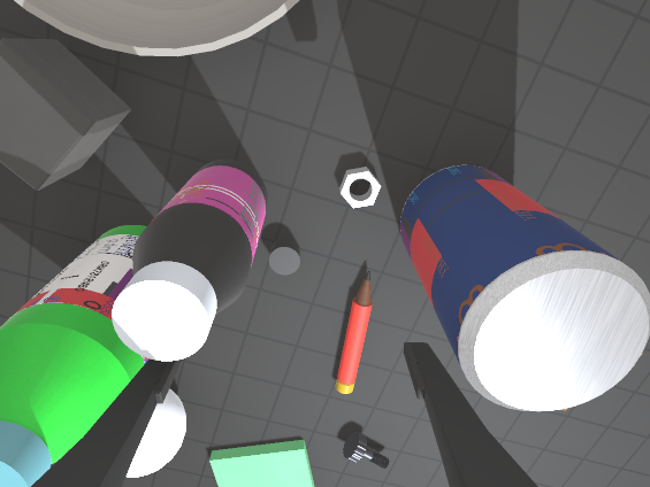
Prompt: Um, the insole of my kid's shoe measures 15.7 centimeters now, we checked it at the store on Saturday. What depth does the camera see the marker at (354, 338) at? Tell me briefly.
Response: Somewhere near 28.3 centimeters.

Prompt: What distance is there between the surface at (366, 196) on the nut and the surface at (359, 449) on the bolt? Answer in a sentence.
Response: They're about 18 centimeters apart.

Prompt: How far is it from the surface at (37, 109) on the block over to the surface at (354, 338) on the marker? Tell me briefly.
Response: Around 20.4 centimeters, point to point.

